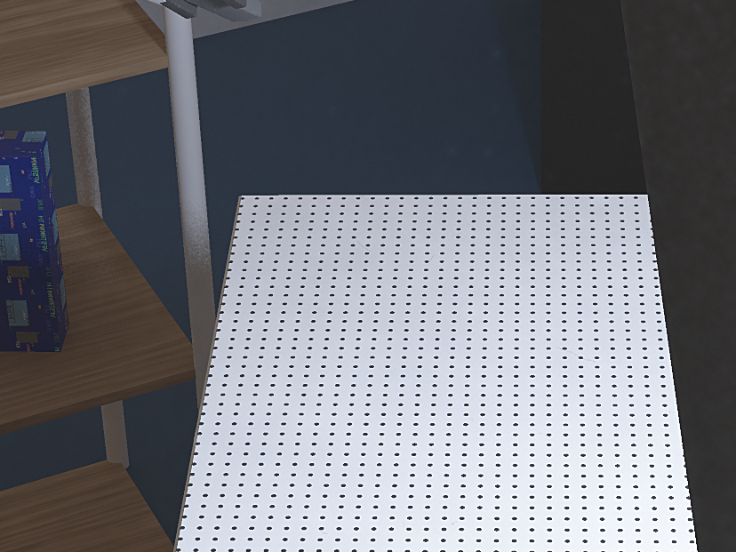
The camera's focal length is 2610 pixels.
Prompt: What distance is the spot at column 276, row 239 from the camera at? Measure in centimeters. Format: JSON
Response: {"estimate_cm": 152.3}

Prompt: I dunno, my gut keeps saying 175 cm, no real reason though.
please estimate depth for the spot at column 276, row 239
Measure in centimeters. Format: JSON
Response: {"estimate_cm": 152.3}

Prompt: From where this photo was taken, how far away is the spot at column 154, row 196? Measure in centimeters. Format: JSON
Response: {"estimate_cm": 281.9}

